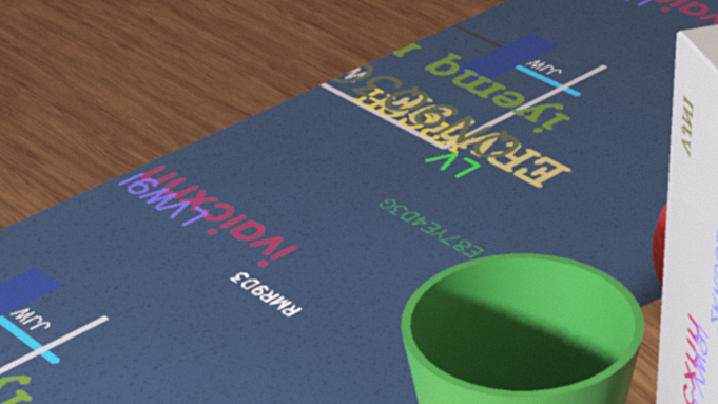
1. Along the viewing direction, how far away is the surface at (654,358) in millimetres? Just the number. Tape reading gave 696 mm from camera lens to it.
696
